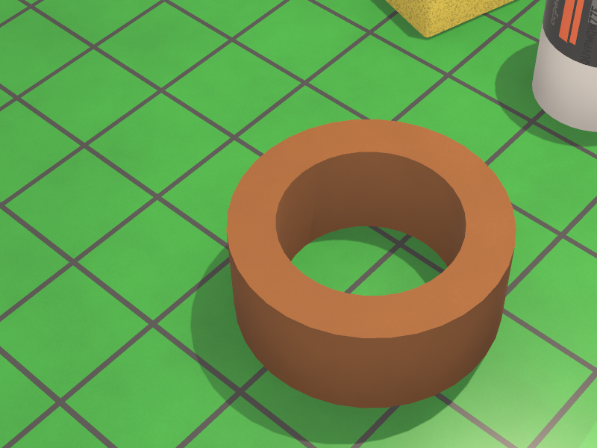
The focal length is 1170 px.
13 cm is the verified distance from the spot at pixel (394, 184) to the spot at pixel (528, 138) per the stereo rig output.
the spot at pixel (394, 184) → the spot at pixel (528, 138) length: 13 cm
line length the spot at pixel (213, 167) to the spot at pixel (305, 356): 19 cm
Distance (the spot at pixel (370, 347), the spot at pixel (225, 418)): 10 cm
